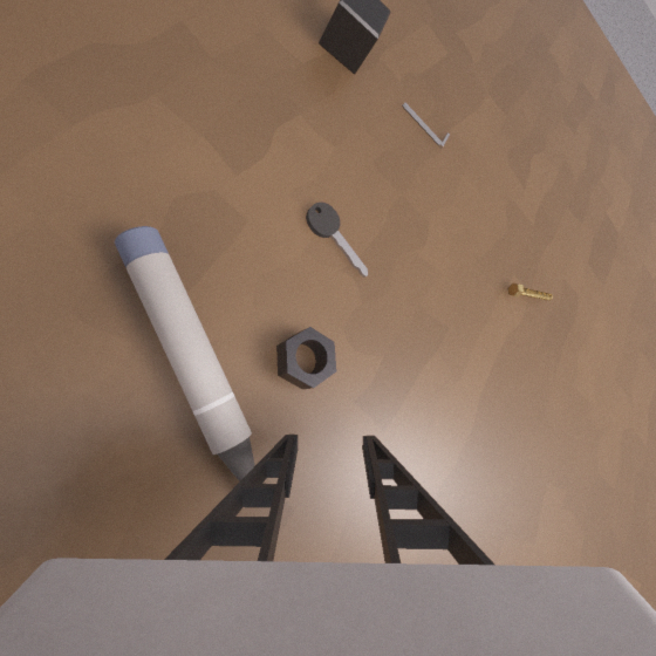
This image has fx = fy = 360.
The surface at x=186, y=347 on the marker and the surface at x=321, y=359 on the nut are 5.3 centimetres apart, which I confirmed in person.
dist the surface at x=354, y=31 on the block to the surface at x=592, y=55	34.6 centimetres
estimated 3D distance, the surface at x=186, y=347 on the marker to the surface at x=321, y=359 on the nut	5.3 centimetres
